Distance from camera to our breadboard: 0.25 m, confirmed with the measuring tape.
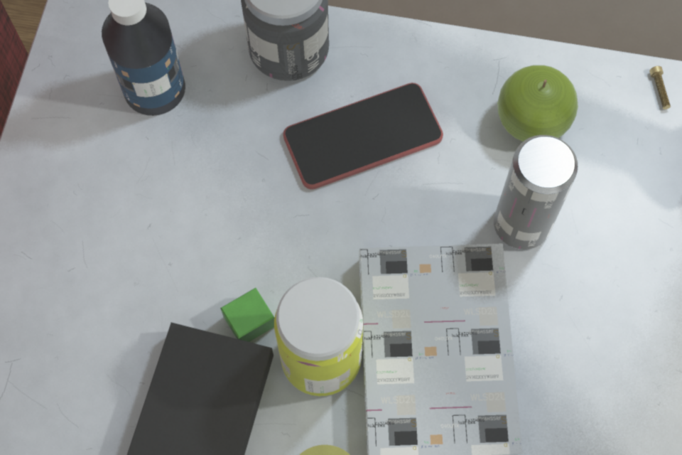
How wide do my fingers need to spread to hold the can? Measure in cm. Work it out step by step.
Distance from the camera ≈ 91.0 cm
Endpoints: (505, 182), (563, 202)
Apparent span = √((563 - 505)² + (202 - 182)²) = 61 px
Focal length ≈ 1090 px
Physical span = distance from the camera × apparent span / focal length = 91.0 × 61 / 1090 = 5.1 cm
